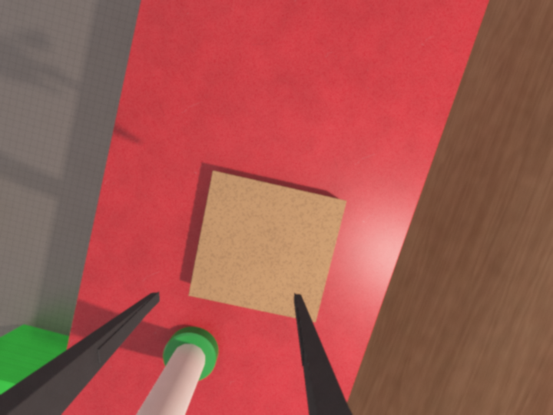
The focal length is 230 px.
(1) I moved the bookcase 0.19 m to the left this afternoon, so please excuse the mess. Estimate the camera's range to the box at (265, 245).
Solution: Roughly 0.346 m.
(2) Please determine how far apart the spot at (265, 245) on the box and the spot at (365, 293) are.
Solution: Roughly 0.198 m.
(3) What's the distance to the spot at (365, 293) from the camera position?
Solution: Roughly 0.392 m.
